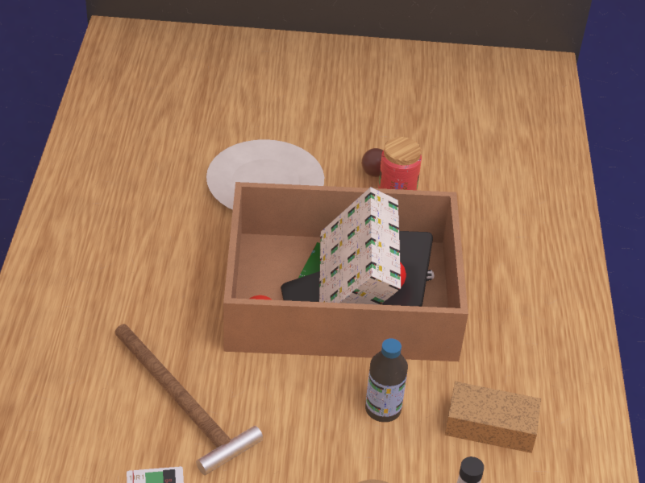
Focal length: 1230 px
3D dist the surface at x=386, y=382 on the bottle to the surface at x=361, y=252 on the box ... 0.24 metres
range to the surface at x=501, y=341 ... 2.12 metres
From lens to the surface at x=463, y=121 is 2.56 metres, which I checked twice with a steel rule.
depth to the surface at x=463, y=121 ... 2.56 metres
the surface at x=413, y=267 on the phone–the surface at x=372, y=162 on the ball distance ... 0.29 metres
